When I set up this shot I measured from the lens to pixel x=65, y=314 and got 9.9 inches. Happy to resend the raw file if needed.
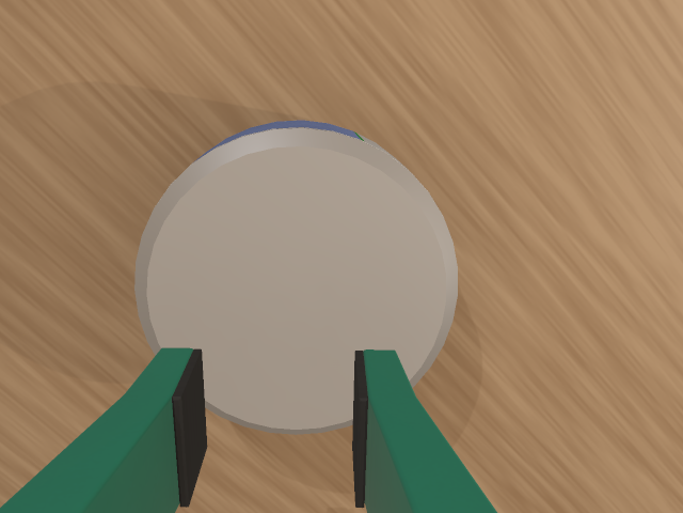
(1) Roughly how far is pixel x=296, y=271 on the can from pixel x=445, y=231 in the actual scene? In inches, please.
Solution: 2 inches
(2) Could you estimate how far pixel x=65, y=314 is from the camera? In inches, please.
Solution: 9.9 inches
